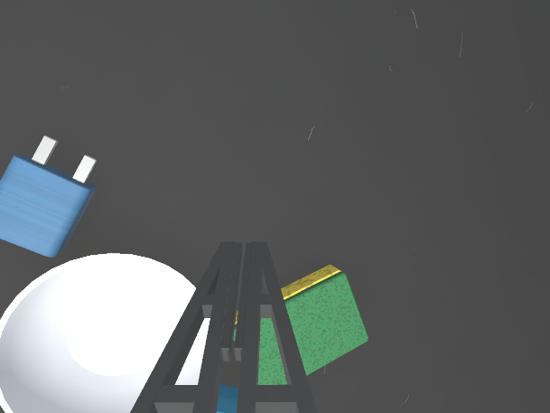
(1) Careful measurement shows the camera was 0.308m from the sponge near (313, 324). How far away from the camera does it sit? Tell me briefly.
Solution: The range from the camera to the sponge near (313, 324) is 0.308m.
